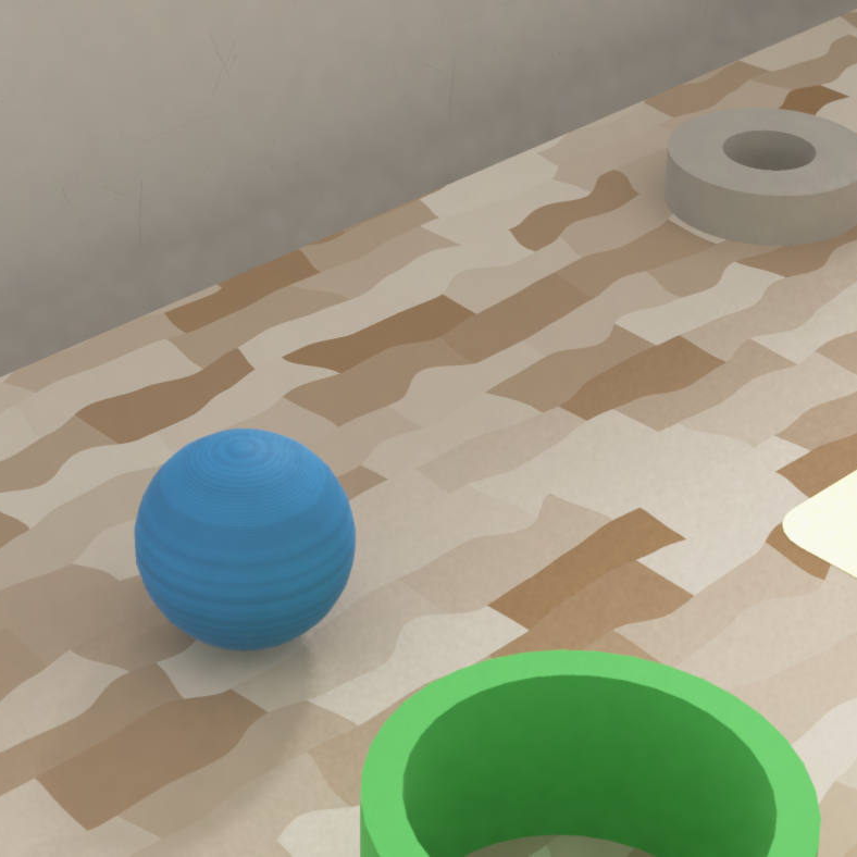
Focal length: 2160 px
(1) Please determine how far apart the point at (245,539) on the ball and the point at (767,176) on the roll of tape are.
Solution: around 29.9 cm
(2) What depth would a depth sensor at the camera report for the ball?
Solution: around 52.6 cm
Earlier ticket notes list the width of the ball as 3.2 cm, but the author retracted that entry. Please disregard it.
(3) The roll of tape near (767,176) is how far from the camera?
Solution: around 73.8 cm
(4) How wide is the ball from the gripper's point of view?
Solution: around 5.5 cm
